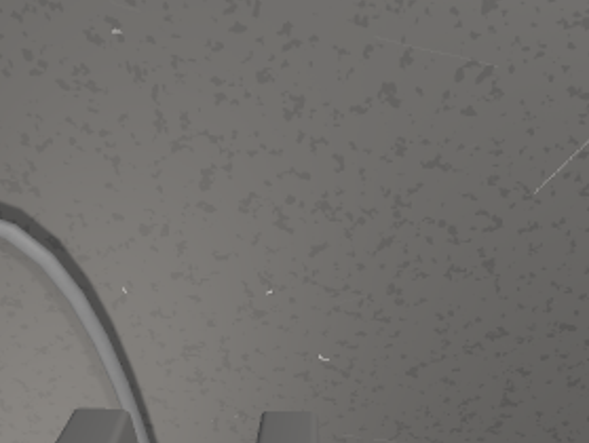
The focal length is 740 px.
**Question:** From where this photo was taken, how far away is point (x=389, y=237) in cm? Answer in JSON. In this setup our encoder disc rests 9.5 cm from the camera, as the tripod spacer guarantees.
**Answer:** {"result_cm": 20.1}

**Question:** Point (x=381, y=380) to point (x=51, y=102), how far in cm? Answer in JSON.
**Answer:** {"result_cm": 12.4}

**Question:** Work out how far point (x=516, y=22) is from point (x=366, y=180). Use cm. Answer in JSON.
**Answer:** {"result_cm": 5.3}

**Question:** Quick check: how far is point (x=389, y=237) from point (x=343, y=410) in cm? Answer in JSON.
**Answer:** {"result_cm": 7.2}

